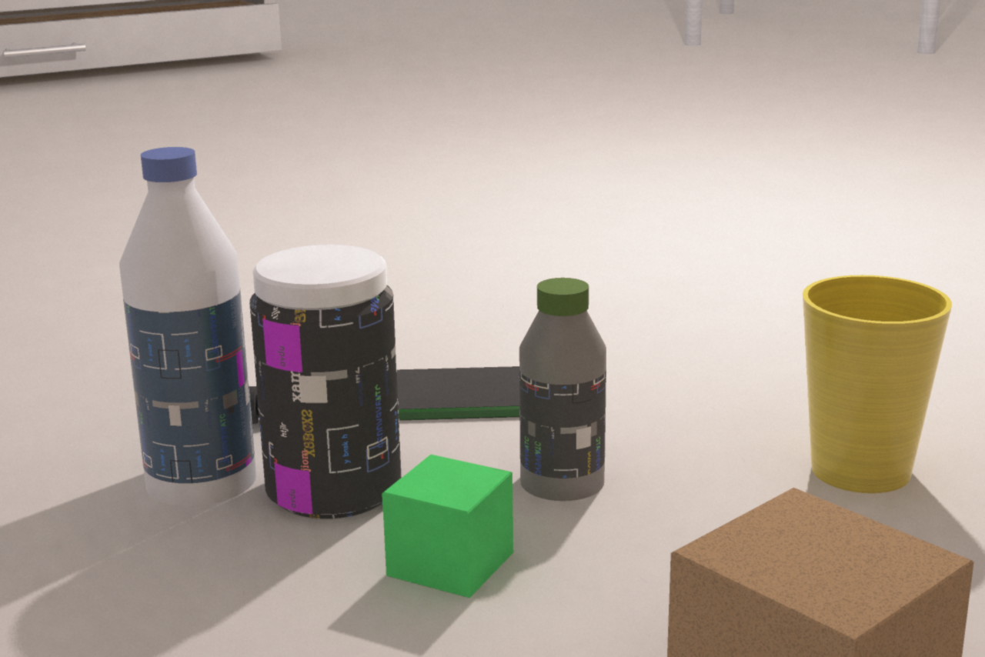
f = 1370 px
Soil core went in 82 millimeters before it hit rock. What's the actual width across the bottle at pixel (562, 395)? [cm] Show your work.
Distance ≈ 79.4 cm
Edge pixels: (519, 389), (606, 389)
Span in pixels = 606 − 519 = 87 px
True span = distance × span in pixels / focal length = 79.4 × 87 / 1370 = 5.0 cm
